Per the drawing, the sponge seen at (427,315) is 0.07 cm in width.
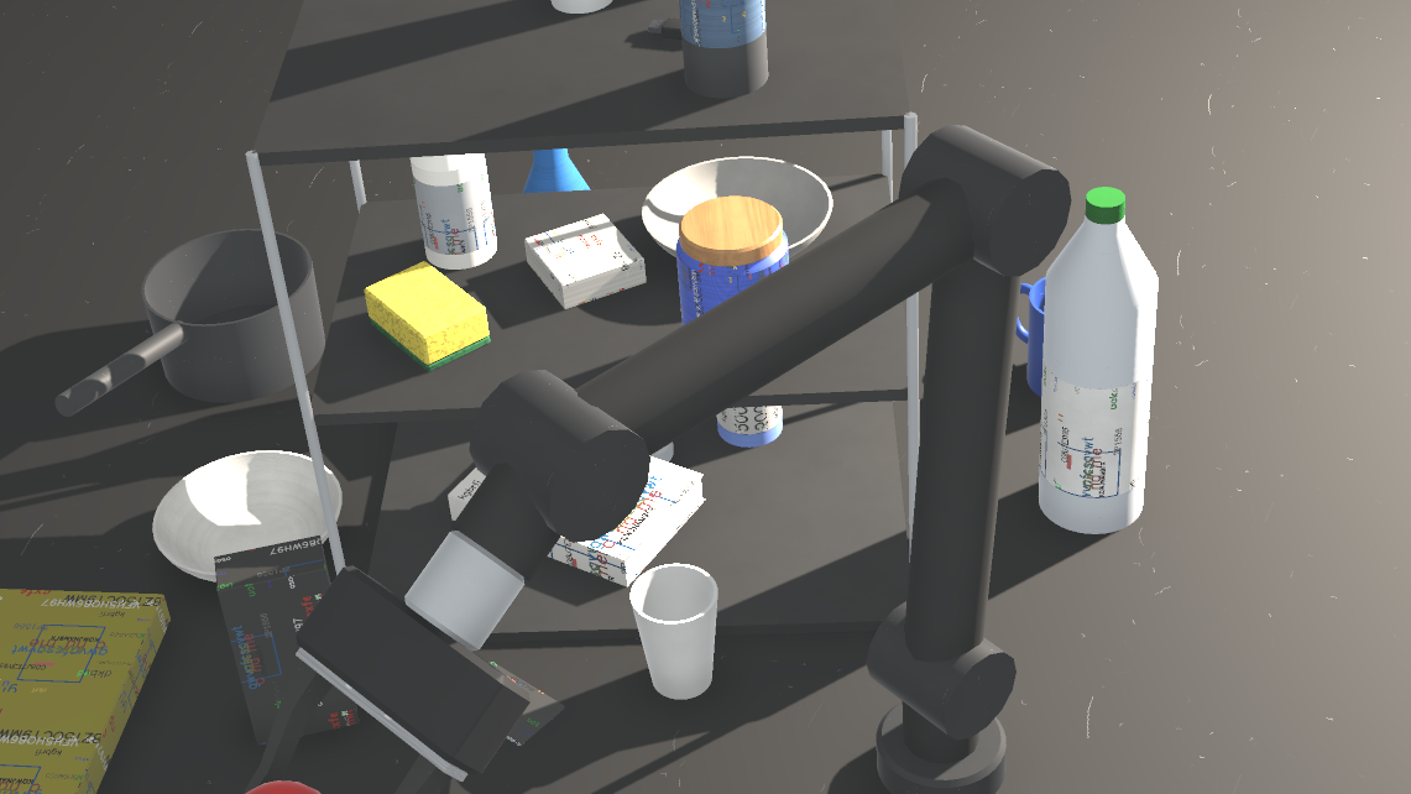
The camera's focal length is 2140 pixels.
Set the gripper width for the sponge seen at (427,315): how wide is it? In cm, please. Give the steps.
0.07 cm can't be right, so I'll go by the picture.
Depth ~ 171.1 cm
Endpoints: (399, 348), (453, 283)
Apparent span = sqrt((453 - 399)**2 + (348 - 283)**2) = 85 px
Actual span = depth * apparent span / focal length = 171.1 * 85 / 2140 = 6.8 cm
